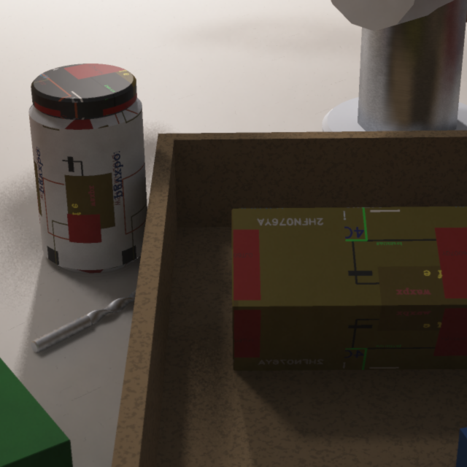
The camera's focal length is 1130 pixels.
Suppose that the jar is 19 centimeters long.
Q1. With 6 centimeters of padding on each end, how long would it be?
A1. 31 centimeters.

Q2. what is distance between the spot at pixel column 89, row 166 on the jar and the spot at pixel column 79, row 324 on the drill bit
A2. 13.8 centimeters.

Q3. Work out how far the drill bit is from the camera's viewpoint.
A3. 94.8 centimeters.

